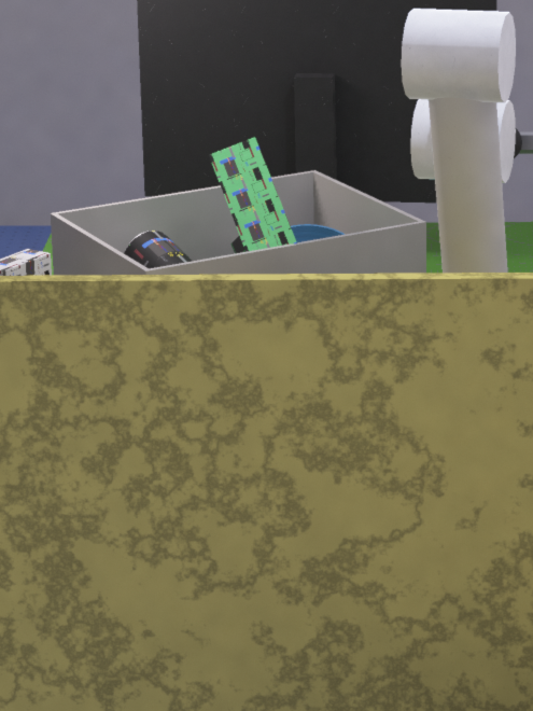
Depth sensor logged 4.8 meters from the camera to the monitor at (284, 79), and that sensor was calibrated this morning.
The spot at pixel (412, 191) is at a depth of 4.8 meters.
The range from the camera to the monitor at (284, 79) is 4.8 meters.
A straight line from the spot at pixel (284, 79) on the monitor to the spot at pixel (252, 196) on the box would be 0.6 meters long.
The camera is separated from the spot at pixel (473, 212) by 3.9 meters.
